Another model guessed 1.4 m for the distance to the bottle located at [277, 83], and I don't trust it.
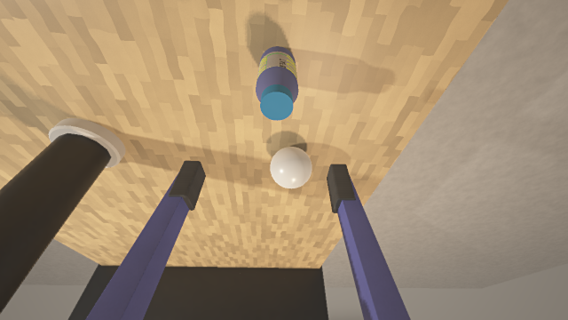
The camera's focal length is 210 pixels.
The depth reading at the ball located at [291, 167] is 0.3 m.
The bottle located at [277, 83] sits 0.19 m from the camera.
